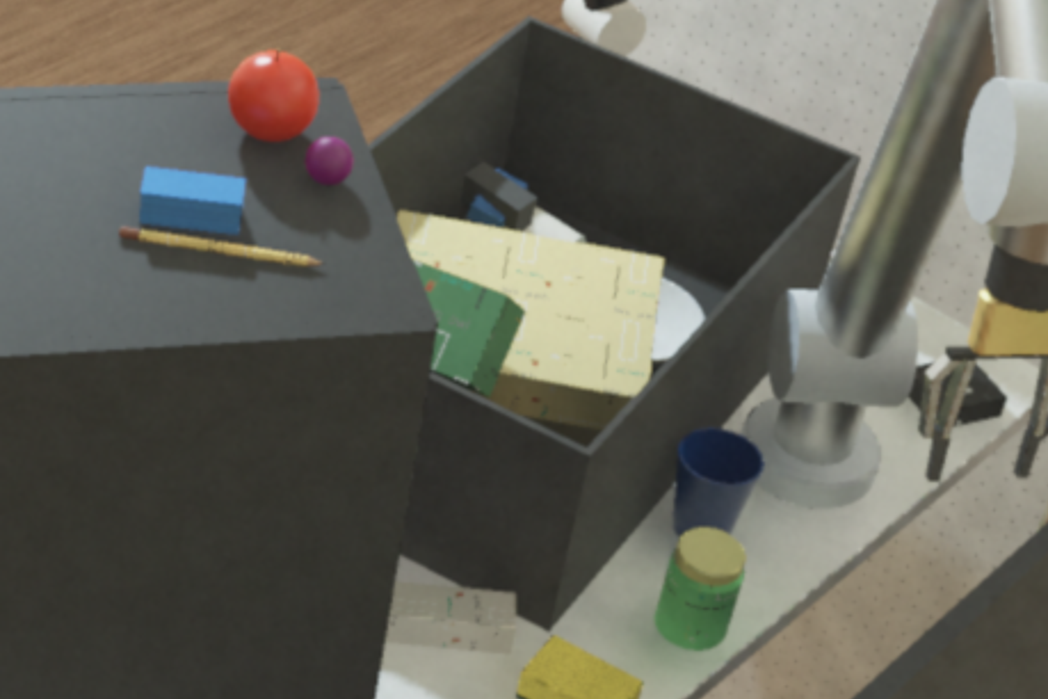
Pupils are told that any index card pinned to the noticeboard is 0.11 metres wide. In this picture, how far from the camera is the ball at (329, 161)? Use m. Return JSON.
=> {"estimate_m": 1.7}
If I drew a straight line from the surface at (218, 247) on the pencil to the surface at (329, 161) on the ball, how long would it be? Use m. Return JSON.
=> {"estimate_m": 0.12}
